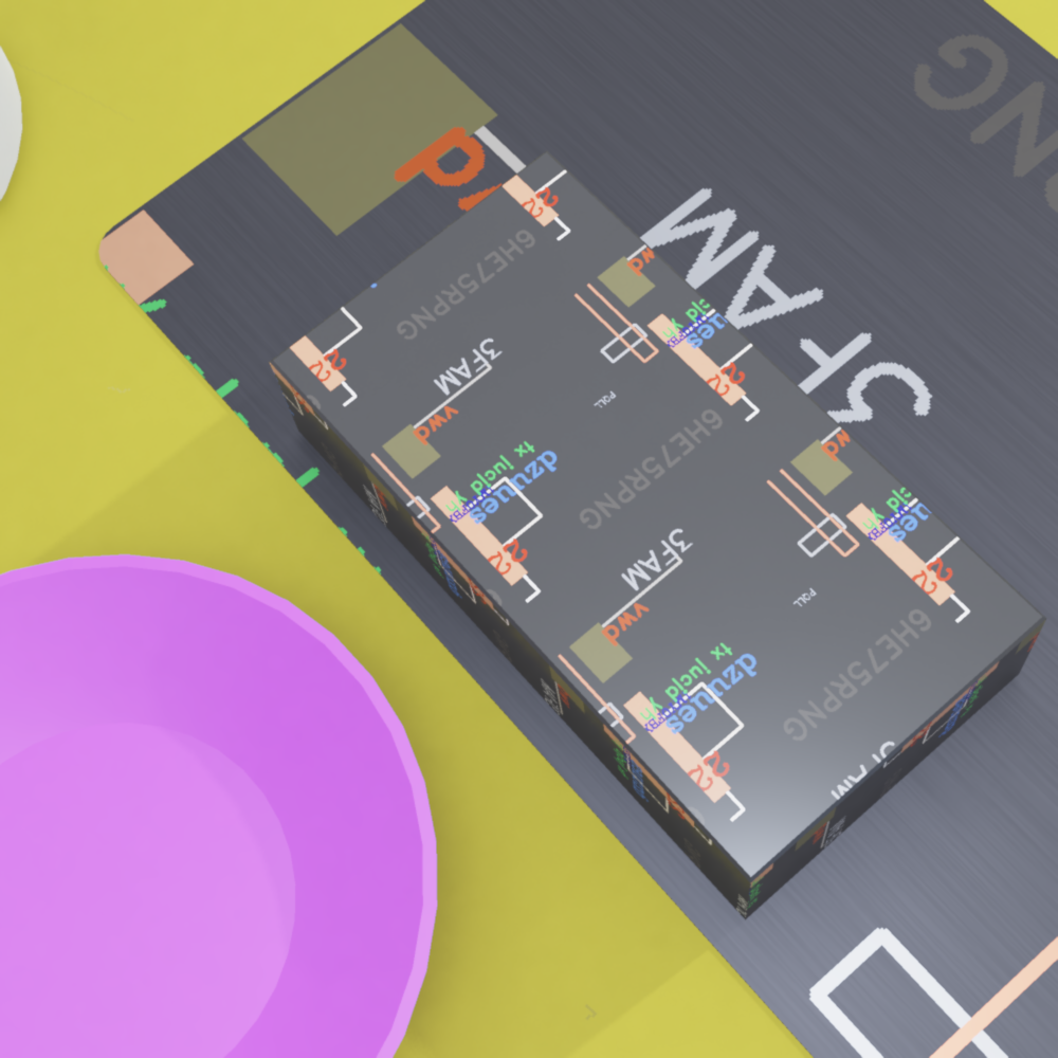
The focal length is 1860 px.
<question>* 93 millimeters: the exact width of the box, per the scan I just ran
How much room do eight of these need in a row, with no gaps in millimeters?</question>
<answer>That comes to 744 millimeters.</answer>
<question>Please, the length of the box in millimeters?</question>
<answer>The true length of the box, not its pixel size, is 170 millimeters.</answer>
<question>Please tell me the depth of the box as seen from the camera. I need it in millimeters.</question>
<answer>The depth of the box is 418 millimeters.</answer>
